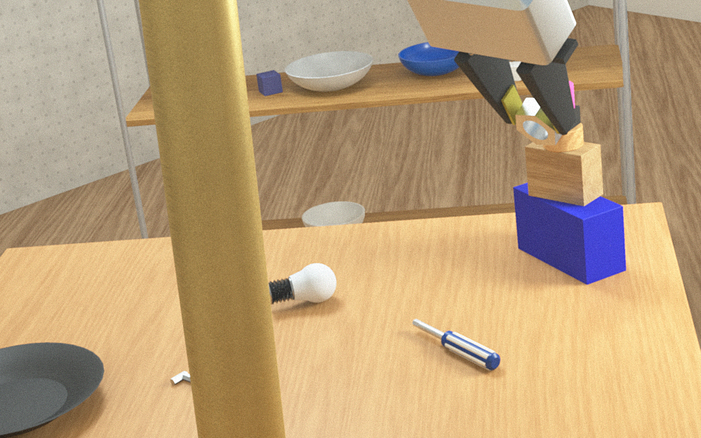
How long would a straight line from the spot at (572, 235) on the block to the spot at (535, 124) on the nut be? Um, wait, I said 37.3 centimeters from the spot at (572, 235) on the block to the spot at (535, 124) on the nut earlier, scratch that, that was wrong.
44.8 centimeters
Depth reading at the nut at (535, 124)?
105.6 centimeters
